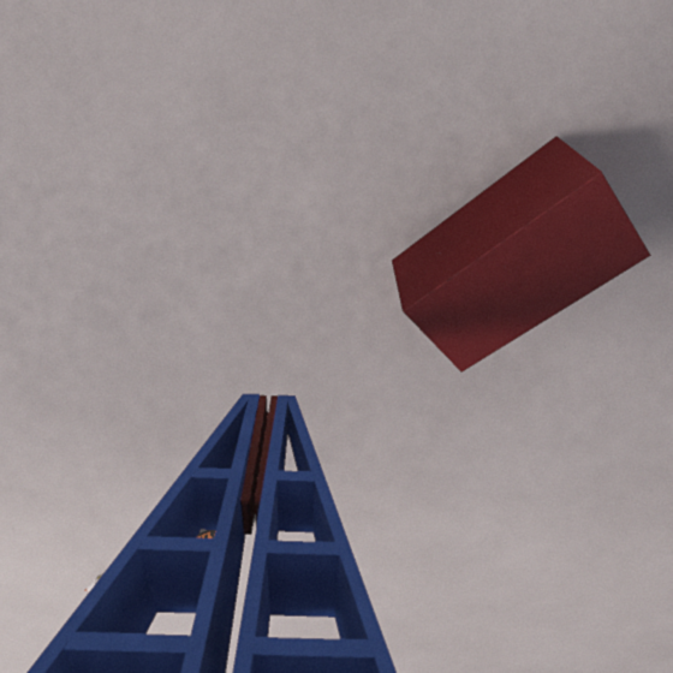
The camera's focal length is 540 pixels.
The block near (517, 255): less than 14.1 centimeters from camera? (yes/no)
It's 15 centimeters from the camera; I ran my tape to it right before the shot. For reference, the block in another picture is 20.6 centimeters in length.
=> no
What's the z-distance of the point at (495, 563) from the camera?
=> The z-distance from the camera to the point at (495, 563) is 29.9 centimeters.
